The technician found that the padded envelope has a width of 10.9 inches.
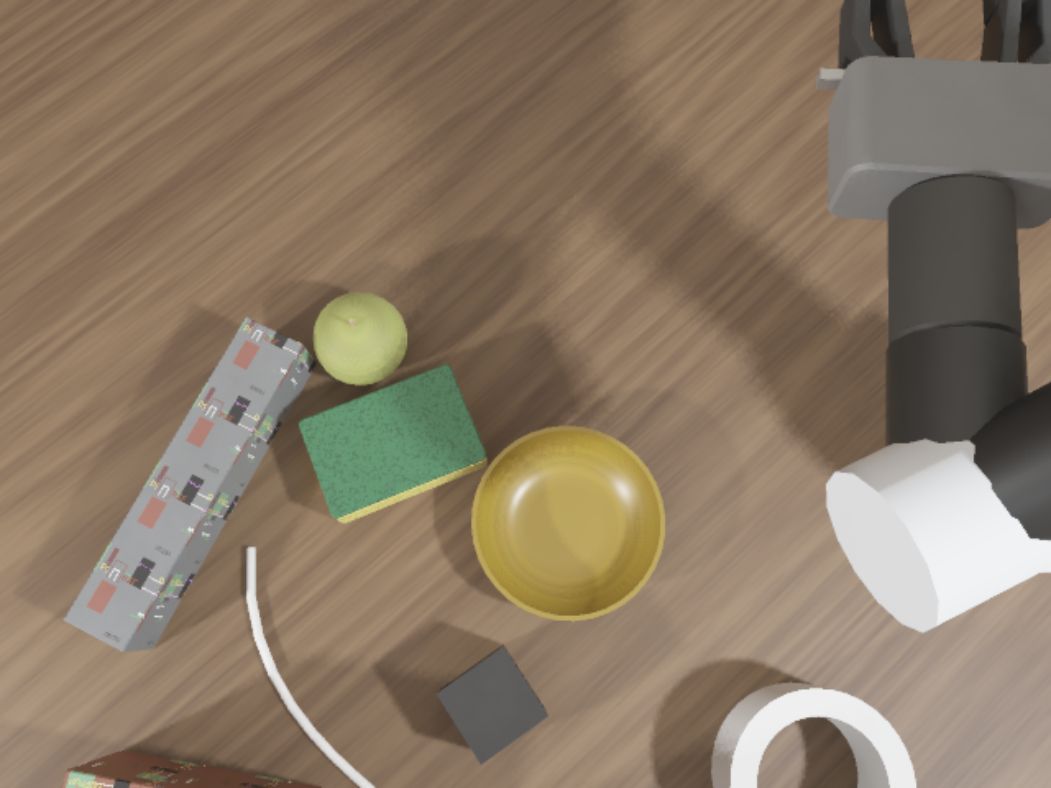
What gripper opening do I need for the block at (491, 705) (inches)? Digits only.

1.8

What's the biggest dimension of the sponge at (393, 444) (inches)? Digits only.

4

